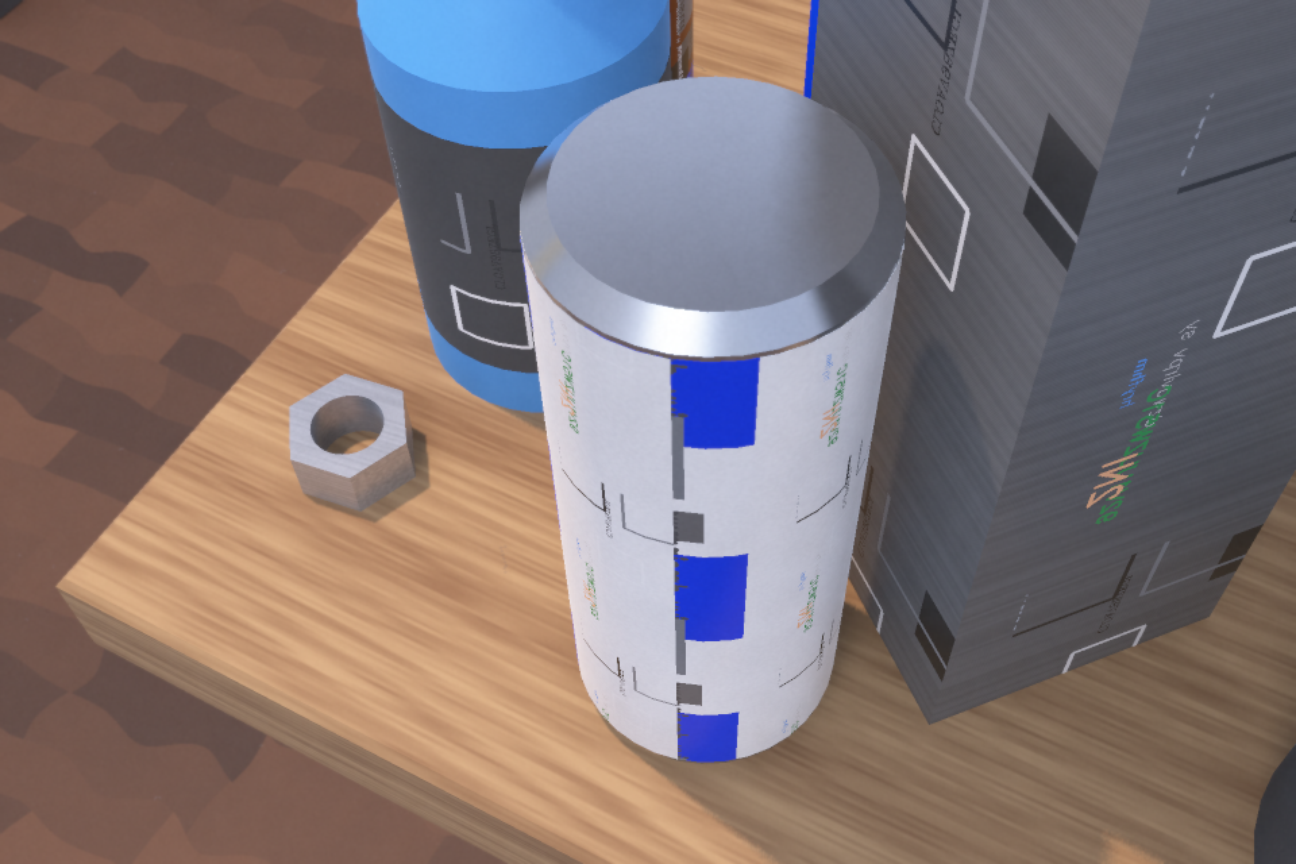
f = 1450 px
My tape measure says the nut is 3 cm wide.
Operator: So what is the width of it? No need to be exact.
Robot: 3 cm
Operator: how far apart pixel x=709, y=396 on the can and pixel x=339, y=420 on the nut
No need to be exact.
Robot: 19 cm
